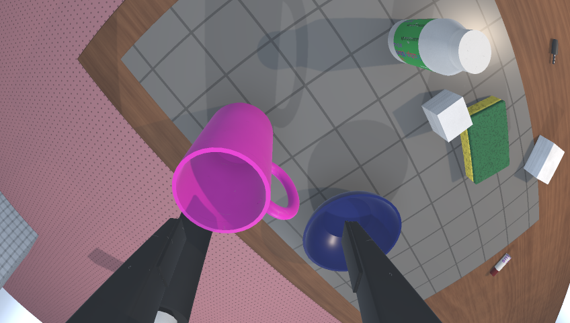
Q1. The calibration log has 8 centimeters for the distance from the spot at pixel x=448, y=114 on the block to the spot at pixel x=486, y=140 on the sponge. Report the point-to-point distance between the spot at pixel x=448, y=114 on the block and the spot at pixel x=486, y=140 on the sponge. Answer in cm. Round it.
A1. 8

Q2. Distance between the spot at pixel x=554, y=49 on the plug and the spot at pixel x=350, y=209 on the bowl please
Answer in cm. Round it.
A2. 37

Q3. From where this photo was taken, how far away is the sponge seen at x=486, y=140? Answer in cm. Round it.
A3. 27

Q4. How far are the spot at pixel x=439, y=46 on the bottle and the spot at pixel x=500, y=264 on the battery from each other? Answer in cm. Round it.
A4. 48

